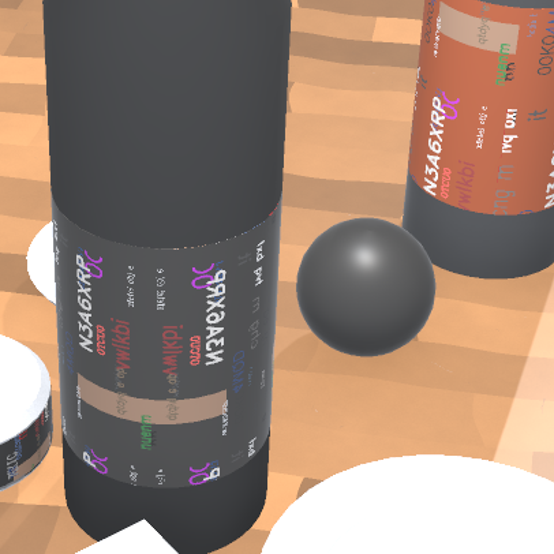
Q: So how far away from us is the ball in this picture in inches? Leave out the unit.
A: 28.3
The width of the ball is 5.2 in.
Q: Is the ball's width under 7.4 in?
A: Yes.
